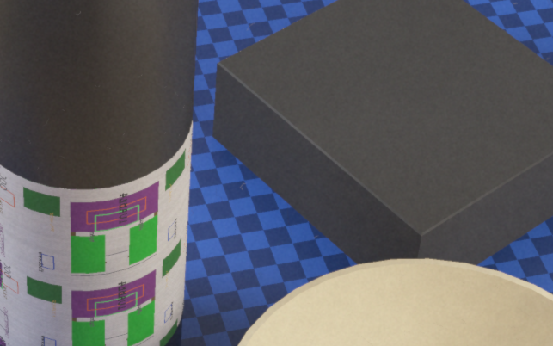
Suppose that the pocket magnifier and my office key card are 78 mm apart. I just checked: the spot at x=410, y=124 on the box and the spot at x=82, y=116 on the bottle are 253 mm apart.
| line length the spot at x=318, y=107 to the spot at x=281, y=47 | 45 mm |
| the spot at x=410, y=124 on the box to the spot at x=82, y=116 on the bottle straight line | 253 mm |
